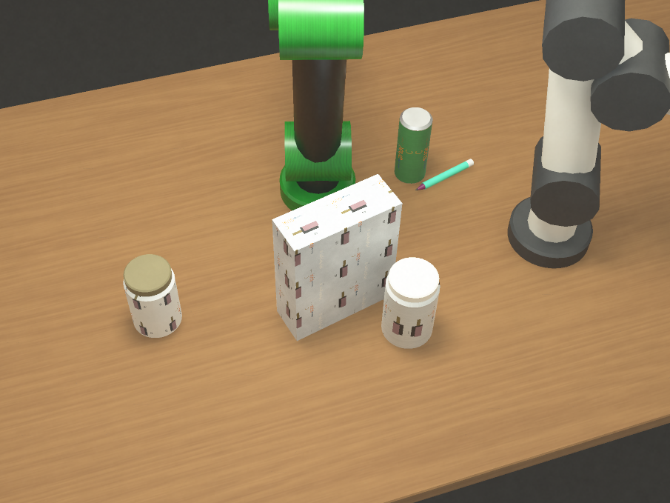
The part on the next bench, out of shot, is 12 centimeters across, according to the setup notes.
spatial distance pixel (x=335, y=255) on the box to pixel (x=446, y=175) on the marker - 38.7 centimeters.
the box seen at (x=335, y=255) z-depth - 129.8 centimeters.
